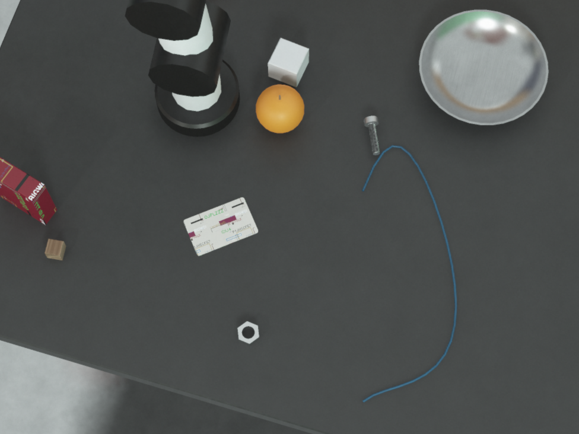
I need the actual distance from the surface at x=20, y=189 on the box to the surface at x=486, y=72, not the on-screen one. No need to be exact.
0.6 m.
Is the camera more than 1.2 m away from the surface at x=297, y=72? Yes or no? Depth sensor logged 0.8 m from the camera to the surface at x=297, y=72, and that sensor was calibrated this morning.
No.
